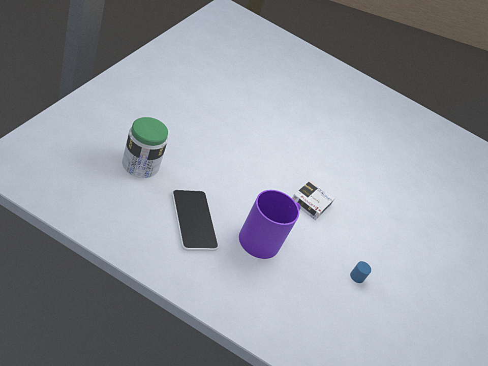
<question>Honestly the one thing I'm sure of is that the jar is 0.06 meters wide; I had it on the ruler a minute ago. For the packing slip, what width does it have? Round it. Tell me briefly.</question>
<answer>0.06 meters</answer>
